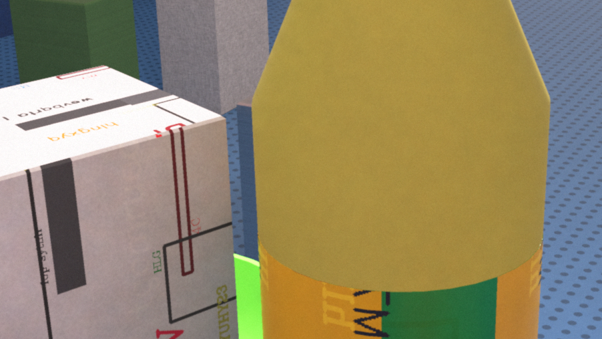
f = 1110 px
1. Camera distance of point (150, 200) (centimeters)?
28.5 cm
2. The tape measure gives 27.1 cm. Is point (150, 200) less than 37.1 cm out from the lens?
Yes
